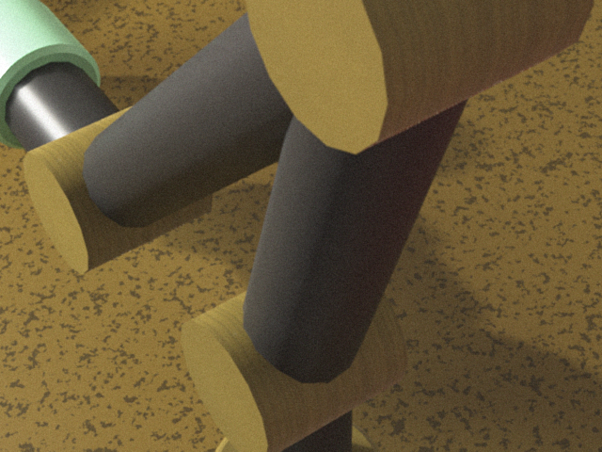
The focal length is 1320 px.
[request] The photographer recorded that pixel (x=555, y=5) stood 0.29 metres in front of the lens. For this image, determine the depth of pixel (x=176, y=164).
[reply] 0.421 metres from the camera.
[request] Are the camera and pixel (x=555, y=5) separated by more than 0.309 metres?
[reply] no
